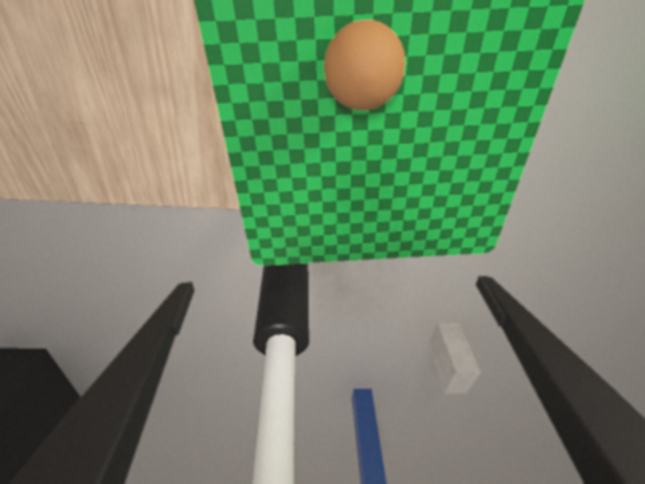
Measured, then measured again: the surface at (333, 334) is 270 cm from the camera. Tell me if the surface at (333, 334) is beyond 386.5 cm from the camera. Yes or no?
No.

